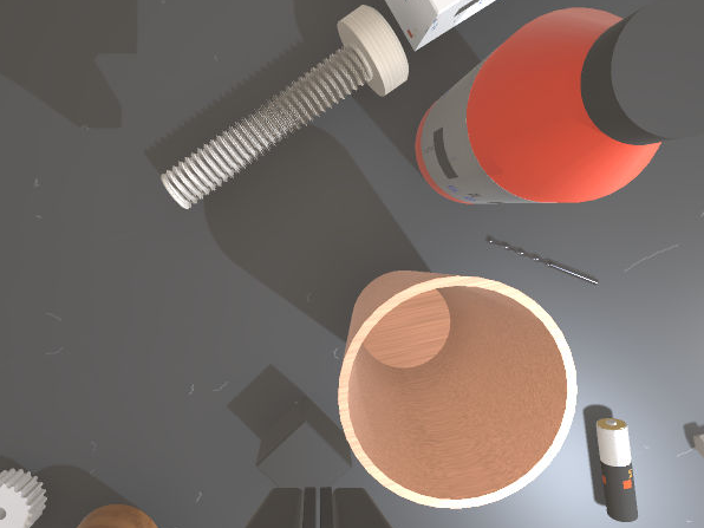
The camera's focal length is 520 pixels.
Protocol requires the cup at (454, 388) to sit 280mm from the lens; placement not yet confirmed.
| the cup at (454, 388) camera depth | 235mm |
